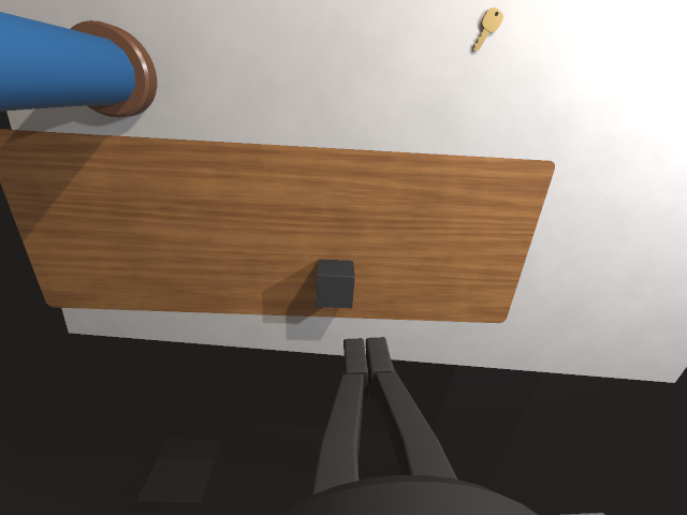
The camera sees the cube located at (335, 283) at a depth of 0.435 m.
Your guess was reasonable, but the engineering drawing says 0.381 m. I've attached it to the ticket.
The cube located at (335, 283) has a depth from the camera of 0.381 m.
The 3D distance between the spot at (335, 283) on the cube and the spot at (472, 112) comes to 0.234 m.
